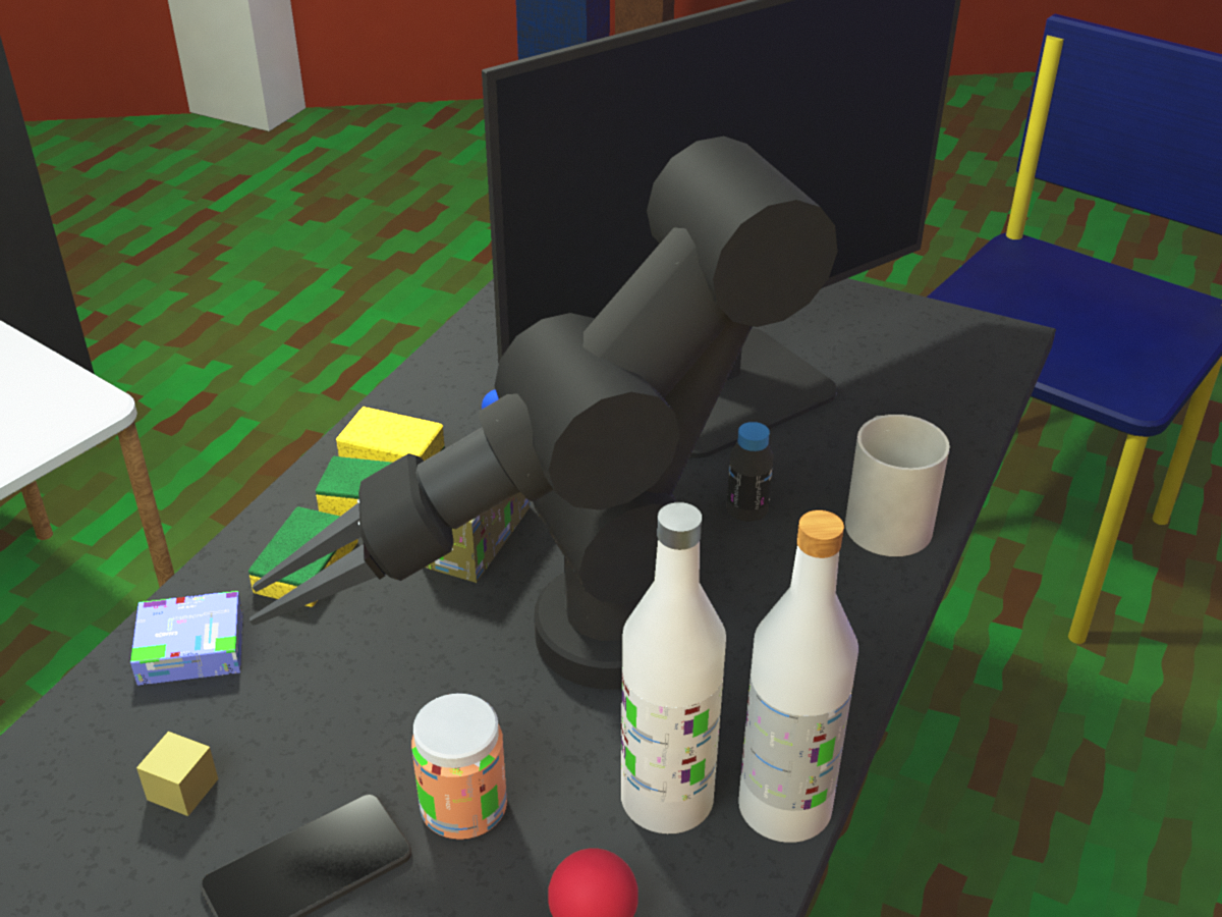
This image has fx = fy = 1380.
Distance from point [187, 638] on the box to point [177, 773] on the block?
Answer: 16.3 centimeters
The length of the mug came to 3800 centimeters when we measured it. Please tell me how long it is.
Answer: I think there's been a mix-up: it looks like 13.7 centimeters, not 3800 centimeters.
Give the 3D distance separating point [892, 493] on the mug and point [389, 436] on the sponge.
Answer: 52.2 centimeters
